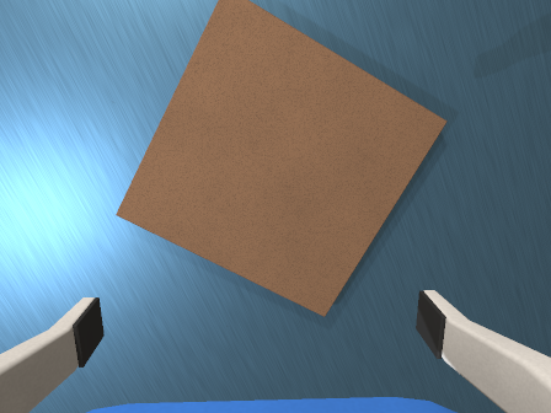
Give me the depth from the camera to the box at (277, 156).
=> 0.39 m
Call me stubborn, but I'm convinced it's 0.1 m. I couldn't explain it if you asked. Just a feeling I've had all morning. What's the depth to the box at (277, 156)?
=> 0.39 m
